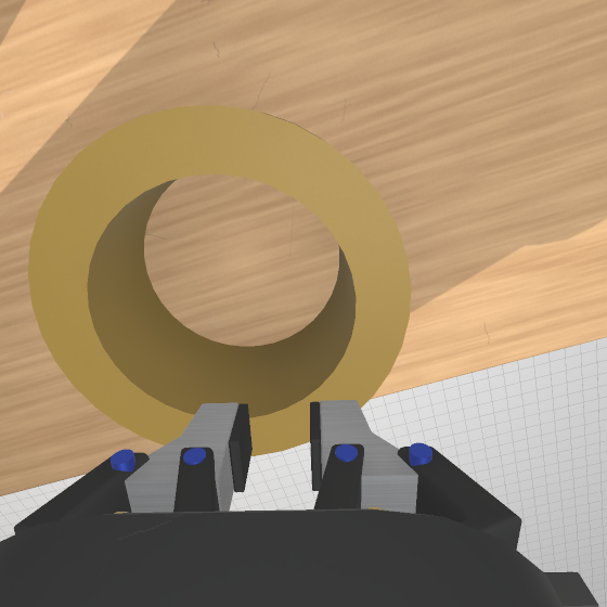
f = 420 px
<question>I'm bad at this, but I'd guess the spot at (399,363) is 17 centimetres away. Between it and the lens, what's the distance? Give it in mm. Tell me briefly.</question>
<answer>It's 184 millimetres away.</answer>
